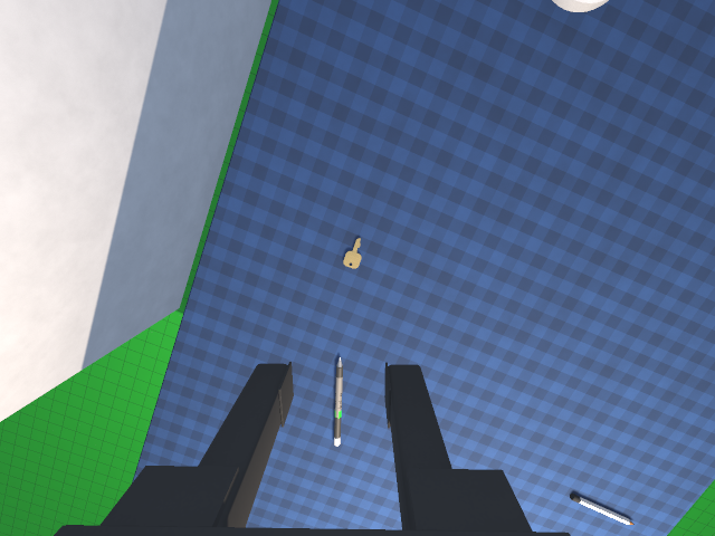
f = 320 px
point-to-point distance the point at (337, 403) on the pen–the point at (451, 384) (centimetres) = 16.1
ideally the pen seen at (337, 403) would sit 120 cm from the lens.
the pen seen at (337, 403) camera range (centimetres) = 44.3
